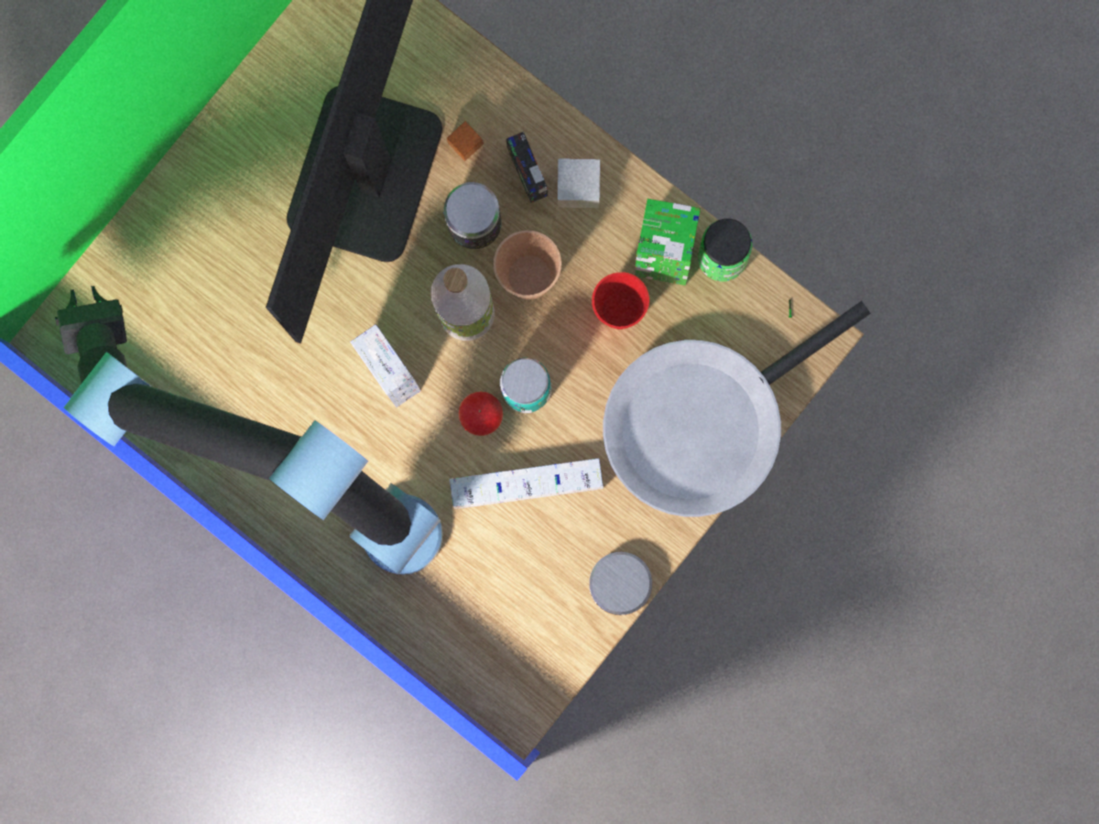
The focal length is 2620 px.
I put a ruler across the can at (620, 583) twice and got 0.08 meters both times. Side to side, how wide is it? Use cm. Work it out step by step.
Actual size = 8.0 cm (as stated)
There's nothing to calculate: the width is 8.0 cm.
